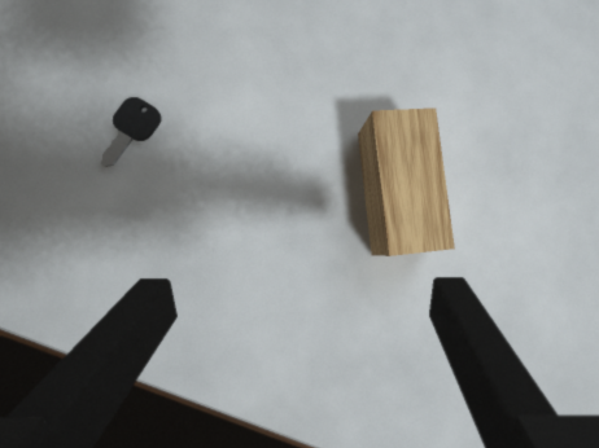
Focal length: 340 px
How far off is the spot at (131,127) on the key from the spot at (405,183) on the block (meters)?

0.156 meters.

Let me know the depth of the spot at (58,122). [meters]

0.204 meters.

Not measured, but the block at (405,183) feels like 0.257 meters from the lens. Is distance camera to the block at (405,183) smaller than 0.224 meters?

Yes.

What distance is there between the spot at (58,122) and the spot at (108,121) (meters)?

0.025 meters.

